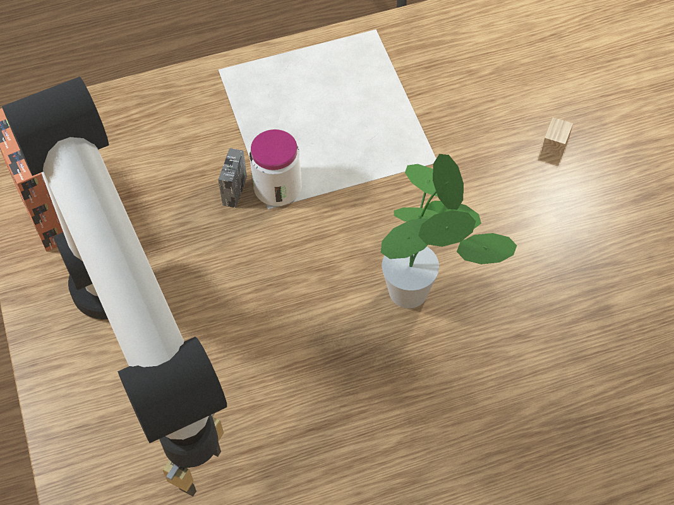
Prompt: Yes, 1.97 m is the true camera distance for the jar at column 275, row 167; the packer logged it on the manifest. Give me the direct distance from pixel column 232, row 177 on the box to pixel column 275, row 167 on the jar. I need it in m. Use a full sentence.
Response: The 3D distance between pixel column 232, row 177 on the box and pixel column 275, row 167 on the jar comes to 0.09 m.

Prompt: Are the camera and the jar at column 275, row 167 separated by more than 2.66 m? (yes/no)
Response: no

